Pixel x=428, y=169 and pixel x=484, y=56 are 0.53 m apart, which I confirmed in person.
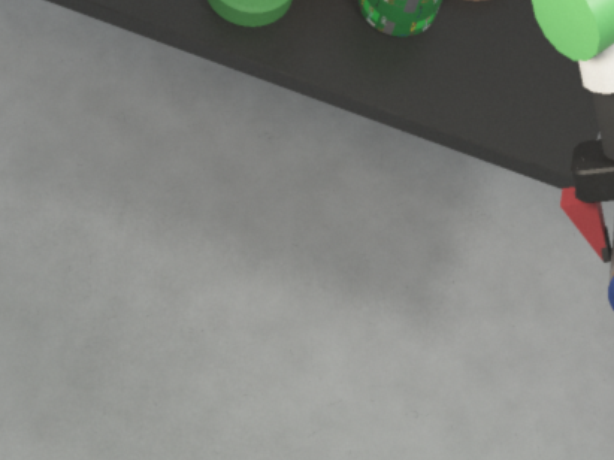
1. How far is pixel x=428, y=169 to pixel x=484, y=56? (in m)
0.53 m
